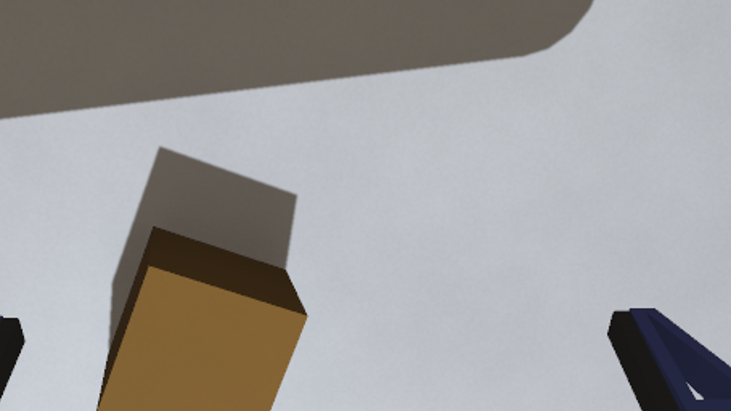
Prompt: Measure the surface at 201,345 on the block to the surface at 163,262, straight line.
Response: Around 1.6 cm.

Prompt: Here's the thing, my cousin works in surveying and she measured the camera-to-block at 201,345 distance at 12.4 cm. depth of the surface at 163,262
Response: Around 12.4 cm.

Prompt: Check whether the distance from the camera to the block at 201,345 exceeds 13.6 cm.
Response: No.

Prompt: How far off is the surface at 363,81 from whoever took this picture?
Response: Around 14.8 cm.

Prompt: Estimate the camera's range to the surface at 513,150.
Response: Around 15.8 cm.

